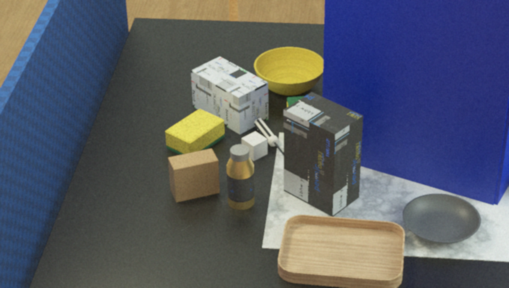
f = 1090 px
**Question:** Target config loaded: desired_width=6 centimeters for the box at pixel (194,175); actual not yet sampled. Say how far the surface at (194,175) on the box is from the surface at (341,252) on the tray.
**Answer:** About 27 centimeters apart.

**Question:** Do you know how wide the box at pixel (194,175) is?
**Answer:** 8 centimeters wide.

